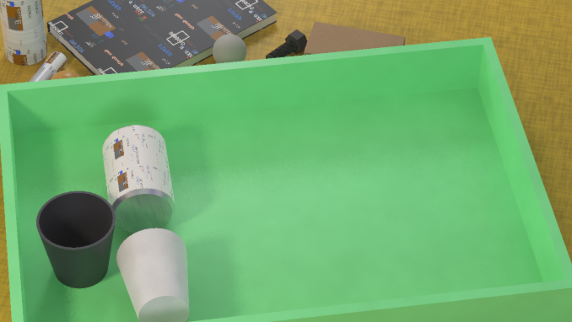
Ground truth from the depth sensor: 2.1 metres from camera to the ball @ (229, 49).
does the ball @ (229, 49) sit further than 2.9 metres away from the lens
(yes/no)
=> no
